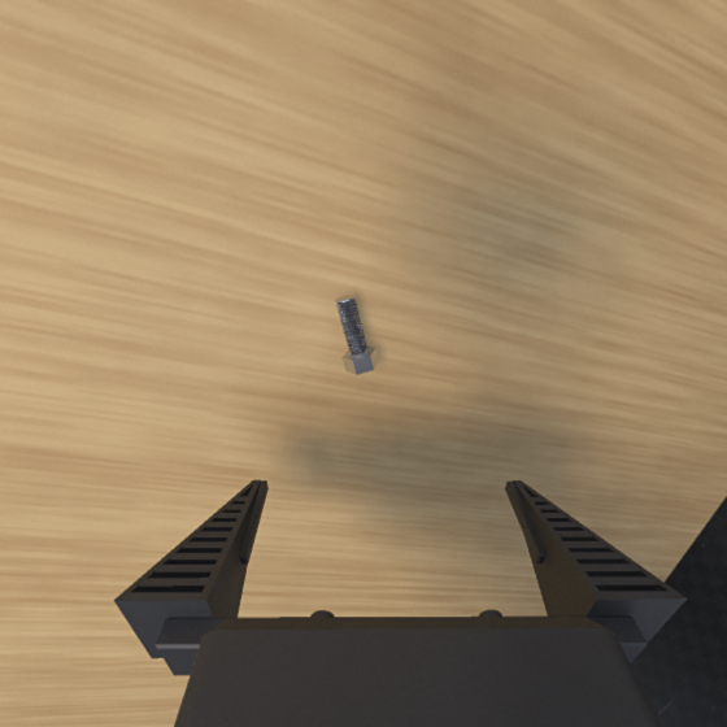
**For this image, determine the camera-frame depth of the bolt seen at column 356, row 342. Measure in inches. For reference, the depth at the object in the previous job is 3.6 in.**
About 5.5 in.

